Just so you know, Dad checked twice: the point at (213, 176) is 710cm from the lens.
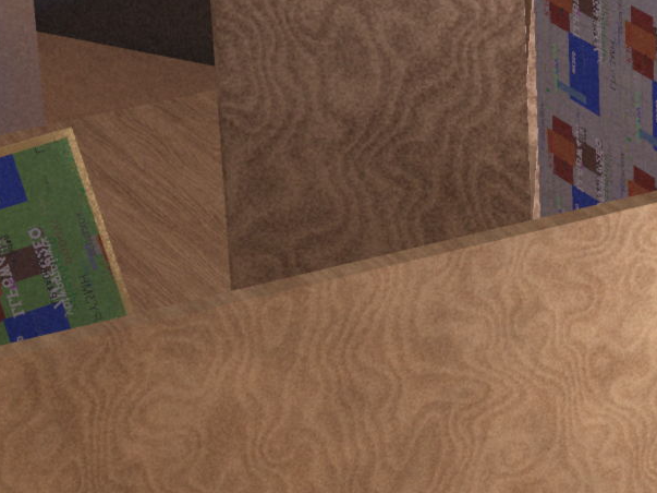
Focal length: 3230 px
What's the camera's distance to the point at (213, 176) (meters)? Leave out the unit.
7.1
